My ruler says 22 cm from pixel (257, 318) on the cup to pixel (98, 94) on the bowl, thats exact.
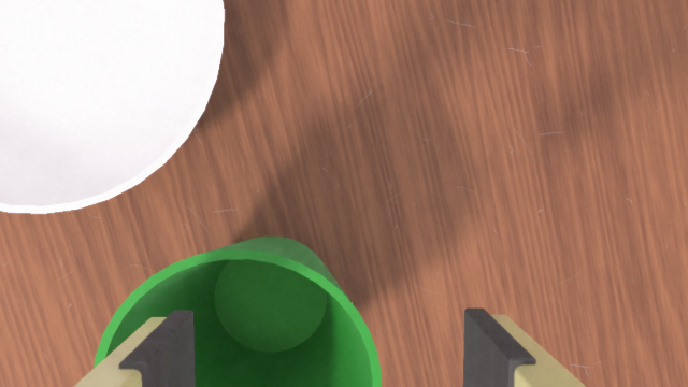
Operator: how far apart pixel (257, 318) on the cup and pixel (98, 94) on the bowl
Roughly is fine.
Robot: 22 cm.
